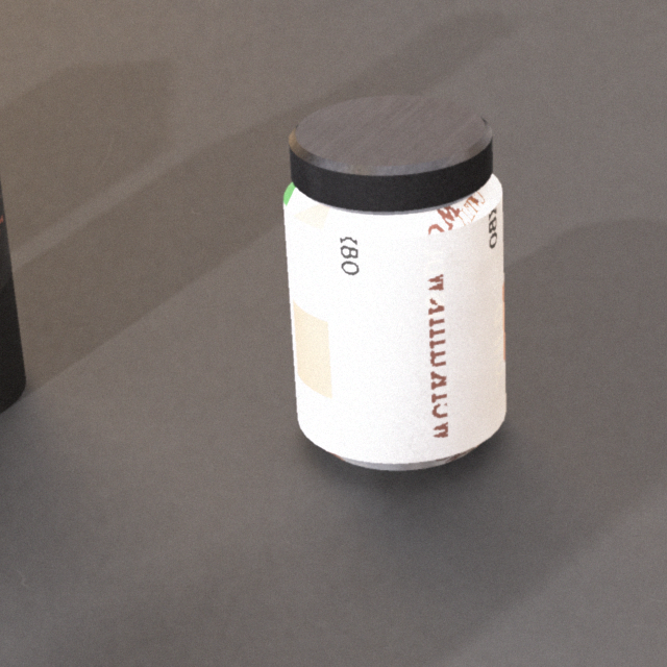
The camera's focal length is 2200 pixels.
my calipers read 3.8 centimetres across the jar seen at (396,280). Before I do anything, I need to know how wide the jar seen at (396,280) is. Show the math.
Physical span = 3.8 cm (from the question)
Answer: 3.8 cm
